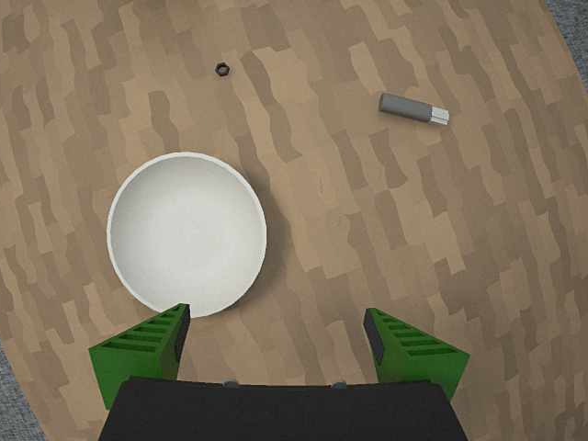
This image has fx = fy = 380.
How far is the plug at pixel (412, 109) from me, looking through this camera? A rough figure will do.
0.27 m.

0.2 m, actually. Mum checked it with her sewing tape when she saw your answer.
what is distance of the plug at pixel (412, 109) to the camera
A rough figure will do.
0.2 m.

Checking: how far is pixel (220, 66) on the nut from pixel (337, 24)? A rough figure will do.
0.07 m.

